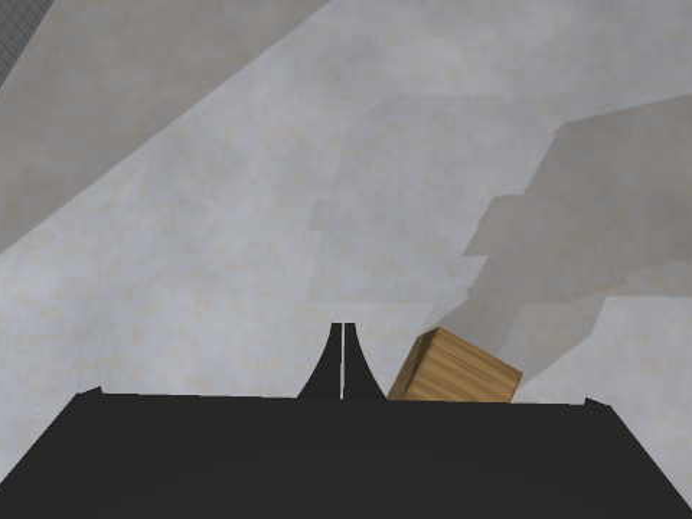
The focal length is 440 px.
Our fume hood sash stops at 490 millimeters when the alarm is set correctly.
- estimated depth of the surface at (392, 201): 222 millimeters
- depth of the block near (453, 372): 156 millimeters
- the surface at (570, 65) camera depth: 246 millimeters
